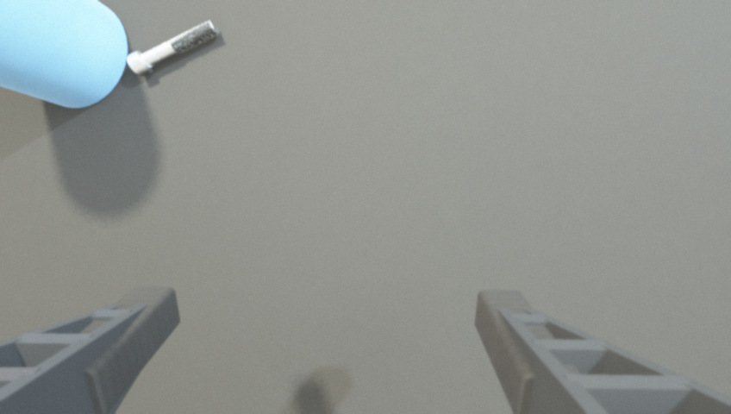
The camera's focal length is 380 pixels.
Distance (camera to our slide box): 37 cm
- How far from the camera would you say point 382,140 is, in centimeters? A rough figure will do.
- Point 382,140 sits about 15 cm away.
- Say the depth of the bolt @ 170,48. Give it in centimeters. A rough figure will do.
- I'd say 16 cm.
